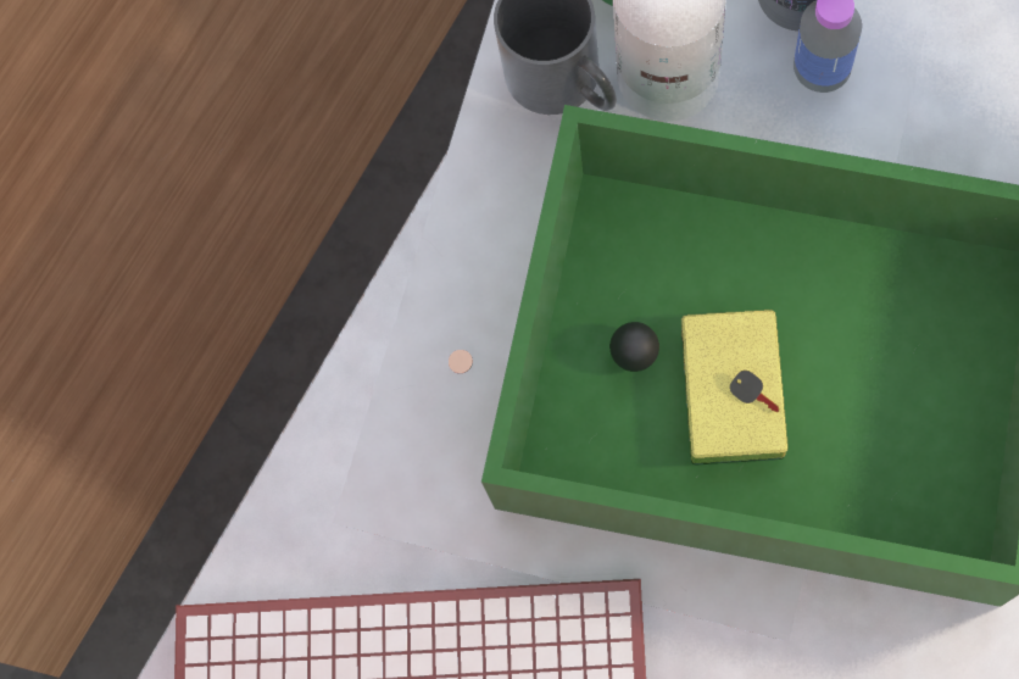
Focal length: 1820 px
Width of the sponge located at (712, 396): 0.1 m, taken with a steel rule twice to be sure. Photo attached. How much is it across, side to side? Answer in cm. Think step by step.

Actual size ≈ 10.0 cm (given)
So the width is 10.0 cm.
